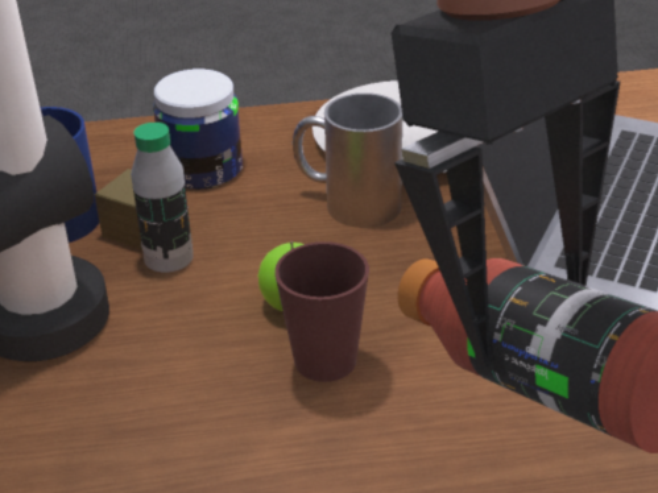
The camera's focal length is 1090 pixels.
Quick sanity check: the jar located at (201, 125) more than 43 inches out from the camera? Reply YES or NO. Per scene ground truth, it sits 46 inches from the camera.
YES.
